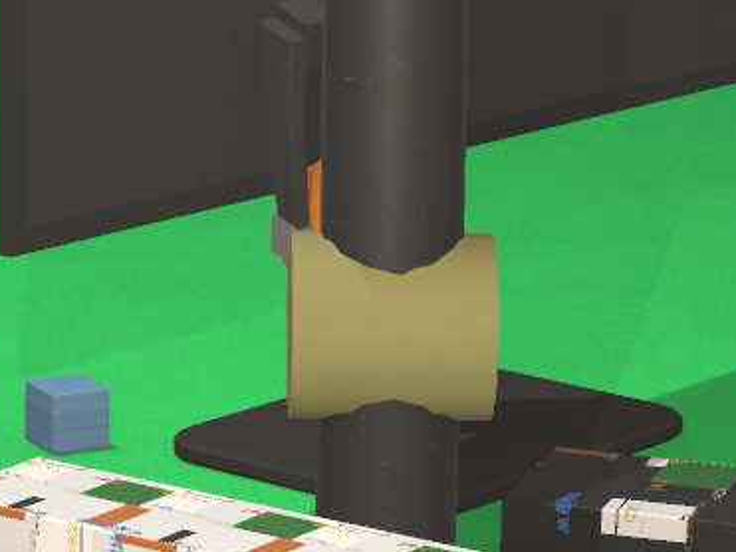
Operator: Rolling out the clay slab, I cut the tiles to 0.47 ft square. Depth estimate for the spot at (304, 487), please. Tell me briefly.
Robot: The depth of the spot at (304, 487) is 6.5 ft.
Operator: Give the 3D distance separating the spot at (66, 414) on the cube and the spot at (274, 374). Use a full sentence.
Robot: The Euclidean distance from the spot at (66, 414) on the cube to the spot at (274, 374) measures 0.6 ft.
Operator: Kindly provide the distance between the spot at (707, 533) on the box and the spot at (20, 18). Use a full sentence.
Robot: Measured in 3D, the distance from the spot at (707, 533) on the box to the spot at (20, 18) is 1.2 ft.
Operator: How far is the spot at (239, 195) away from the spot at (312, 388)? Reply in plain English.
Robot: Straight-line distance, the spot at (239, 195) to the spot at (312, 388): 1.4 ft.
